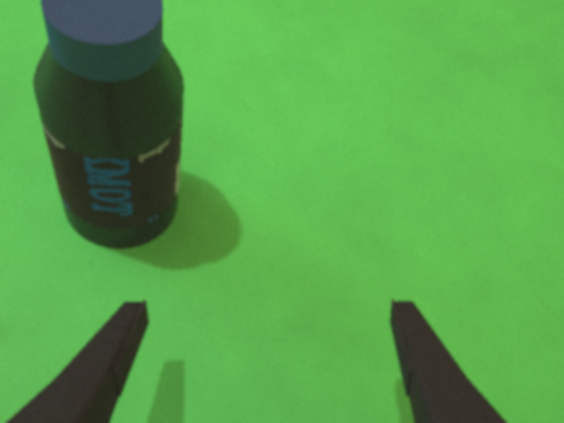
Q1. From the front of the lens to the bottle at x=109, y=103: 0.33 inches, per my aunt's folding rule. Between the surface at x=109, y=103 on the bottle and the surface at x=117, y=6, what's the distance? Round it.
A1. approximately 1 inch

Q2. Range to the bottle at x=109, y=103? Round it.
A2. That 0.33 inches doesn't fit this picture. I'd estimate 7 inches.

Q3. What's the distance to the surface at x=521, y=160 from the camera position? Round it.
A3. approximately 11 inches

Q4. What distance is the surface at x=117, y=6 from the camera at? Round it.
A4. approximately 6 inches

